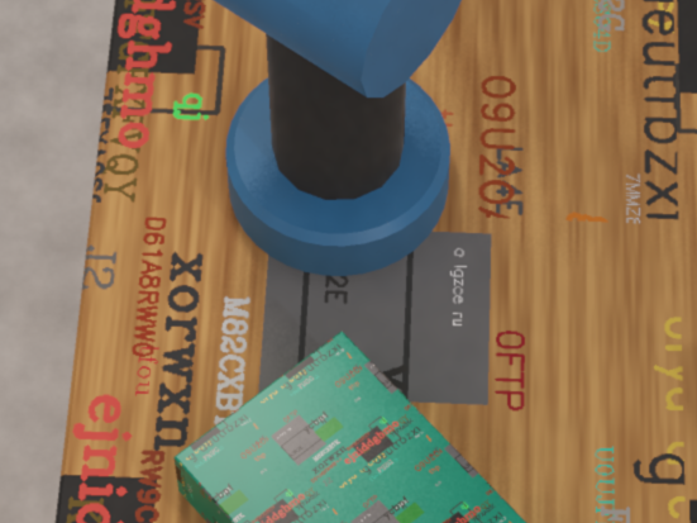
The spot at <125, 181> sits 1176 millimeters from the camera.
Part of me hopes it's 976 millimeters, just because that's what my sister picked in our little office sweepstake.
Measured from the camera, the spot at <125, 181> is 1176 millimeters away.
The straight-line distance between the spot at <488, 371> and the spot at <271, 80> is 164 millimeters.
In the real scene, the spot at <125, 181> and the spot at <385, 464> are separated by 204 millimeters, point to point.
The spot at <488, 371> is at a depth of 1126 millimeters.
